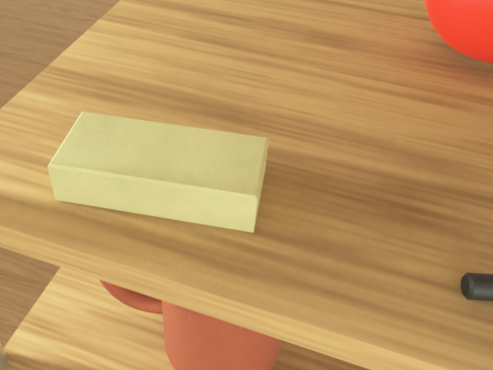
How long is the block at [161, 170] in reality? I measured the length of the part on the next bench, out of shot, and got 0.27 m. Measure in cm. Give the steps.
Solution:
Depth: about 19.3 cm
Opposite edges: (56, 151), (261, 185)
Size in pixels = sqrt((261 - 56)^2 + (185 - 151)^2) = 208 px
Focal length: about 540 px
Real size = depth * size in pixels / focal length = 19.3 * 208 / 540 = 7.4 cm
